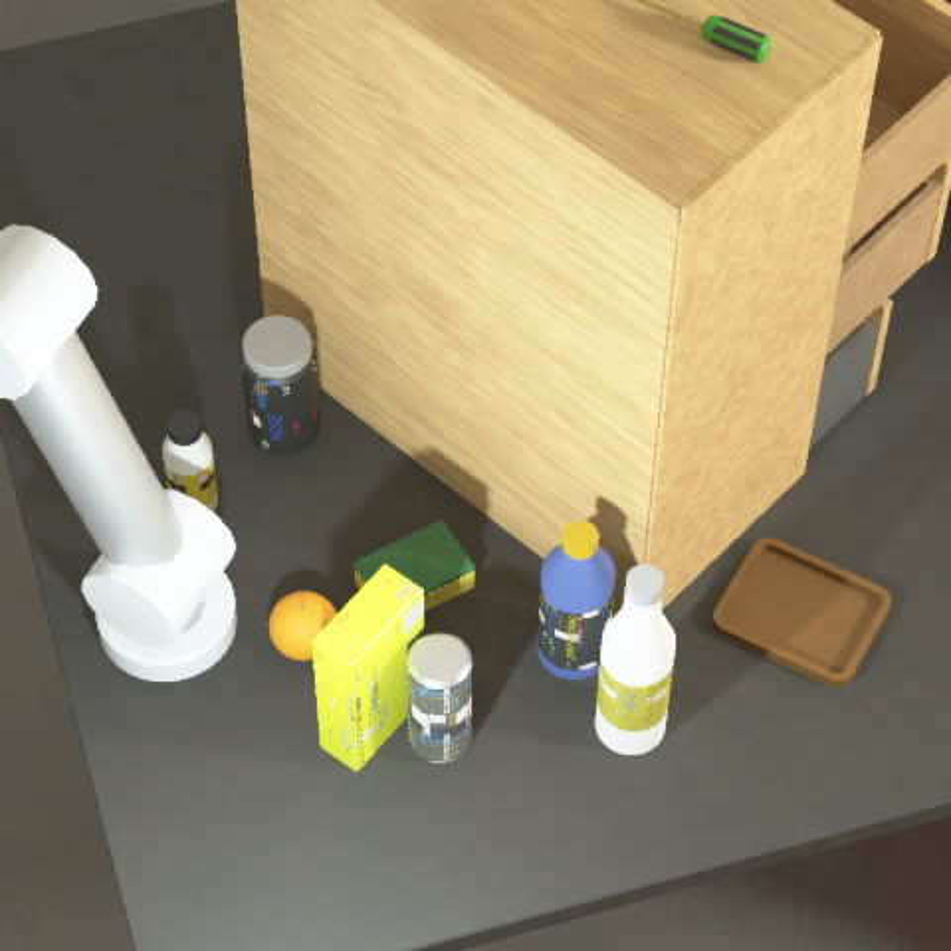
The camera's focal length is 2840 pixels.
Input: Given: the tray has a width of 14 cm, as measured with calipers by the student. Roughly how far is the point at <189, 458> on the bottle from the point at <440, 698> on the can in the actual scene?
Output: about 35 cm
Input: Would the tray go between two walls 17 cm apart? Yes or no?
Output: yes
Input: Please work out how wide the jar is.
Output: about 7 cm
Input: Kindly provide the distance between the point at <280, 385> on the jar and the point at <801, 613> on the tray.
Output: about 52 cm
